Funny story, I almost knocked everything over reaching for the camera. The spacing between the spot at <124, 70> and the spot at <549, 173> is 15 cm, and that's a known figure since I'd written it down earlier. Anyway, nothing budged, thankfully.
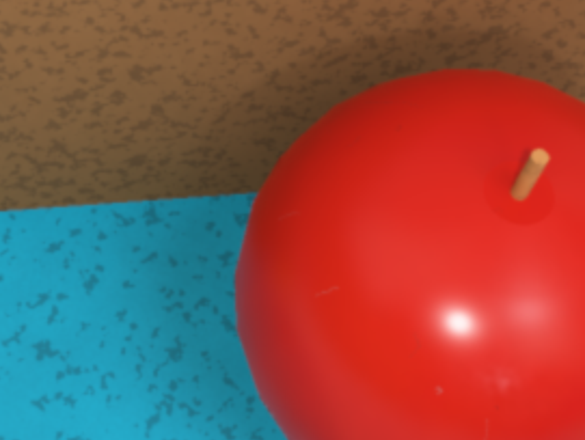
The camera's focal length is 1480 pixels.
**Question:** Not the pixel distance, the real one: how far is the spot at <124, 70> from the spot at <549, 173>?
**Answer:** Straight line: 15 cm.

